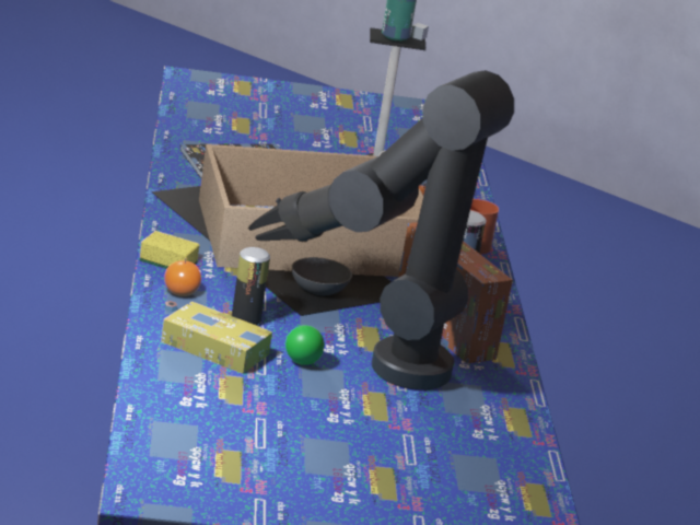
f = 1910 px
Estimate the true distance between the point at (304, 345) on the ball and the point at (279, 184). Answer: 0.67 m
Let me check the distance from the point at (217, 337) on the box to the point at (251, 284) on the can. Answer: 0.15 m
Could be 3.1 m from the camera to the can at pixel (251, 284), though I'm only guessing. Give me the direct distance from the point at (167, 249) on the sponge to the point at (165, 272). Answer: 0.09 m
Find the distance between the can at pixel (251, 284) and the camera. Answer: 3.29 m
